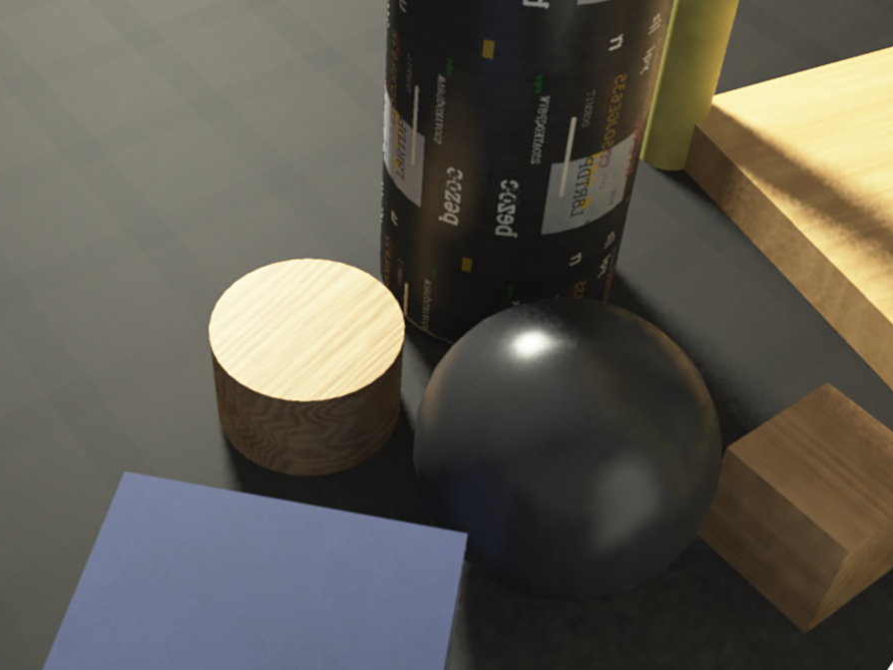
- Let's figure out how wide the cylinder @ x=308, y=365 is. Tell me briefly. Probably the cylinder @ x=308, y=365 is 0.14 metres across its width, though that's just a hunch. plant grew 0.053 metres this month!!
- It measures about 0.046 metres.
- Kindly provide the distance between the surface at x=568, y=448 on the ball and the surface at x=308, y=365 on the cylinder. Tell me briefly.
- approx 0.078 metres
